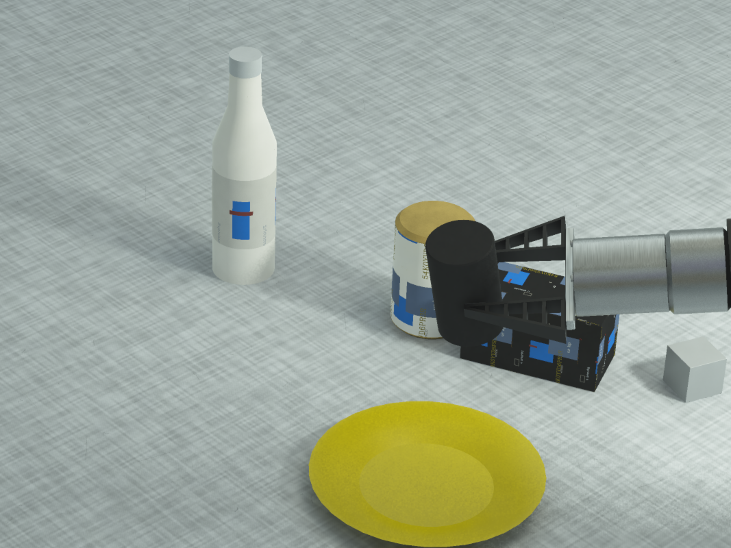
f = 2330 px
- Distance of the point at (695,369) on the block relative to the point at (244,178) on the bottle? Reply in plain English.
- roughly 45 centimetres
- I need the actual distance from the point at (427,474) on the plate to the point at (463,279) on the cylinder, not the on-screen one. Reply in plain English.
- Roughly 46 centimetres in a straight line.
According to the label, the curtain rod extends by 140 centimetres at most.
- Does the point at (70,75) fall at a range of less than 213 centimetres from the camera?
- no
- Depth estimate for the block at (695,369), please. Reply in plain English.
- Approximately 206 centimetres.
